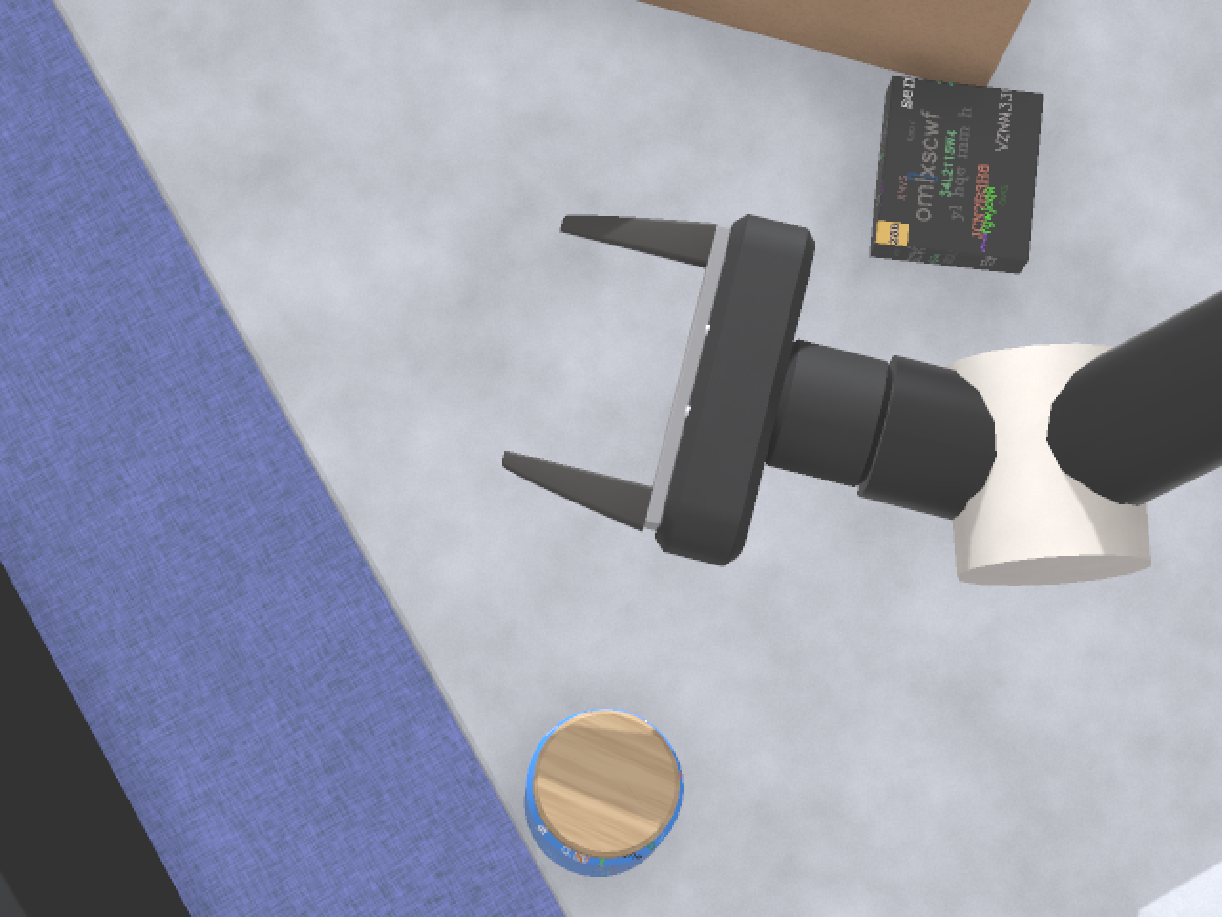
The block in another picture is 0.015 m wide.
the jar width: 0.064 m
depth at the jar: 1.2 m
